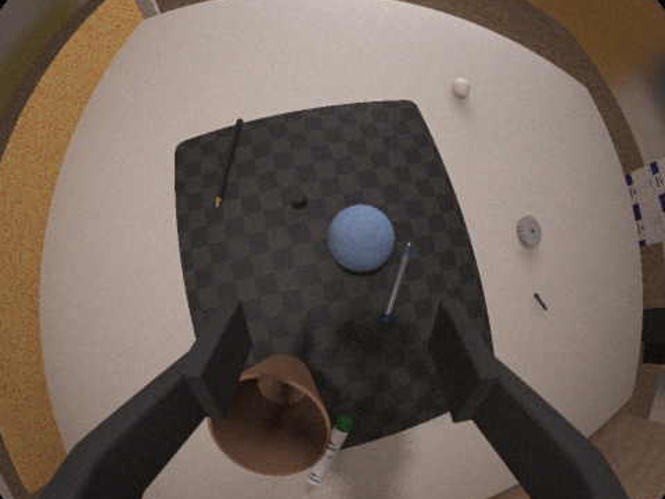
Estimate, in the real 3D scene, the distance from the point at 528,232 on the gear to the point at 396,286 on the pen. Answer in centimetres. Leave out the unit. 22.5
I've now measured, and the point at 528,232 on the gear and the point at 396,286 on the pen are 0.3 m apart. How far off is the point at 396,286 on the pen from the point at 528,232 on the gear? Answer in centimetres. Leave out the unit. 30
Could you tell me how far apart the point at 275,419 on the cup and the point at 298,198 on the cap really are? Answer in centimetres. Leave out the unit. 30.8
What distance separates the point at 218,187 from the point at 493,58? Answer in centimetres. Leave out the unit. 84.1
